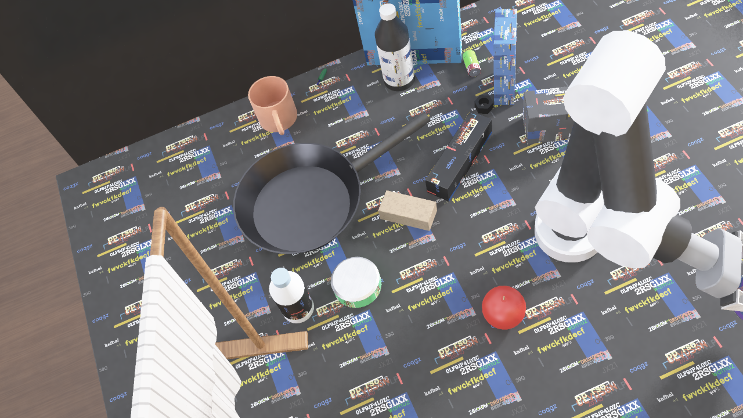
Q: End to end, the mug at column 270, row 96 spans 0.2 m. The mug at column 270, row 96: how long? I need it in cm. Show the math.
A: Actual size = 20.0 cm (as stated)
There's nothing to calculate: the length is 20.0 cm.
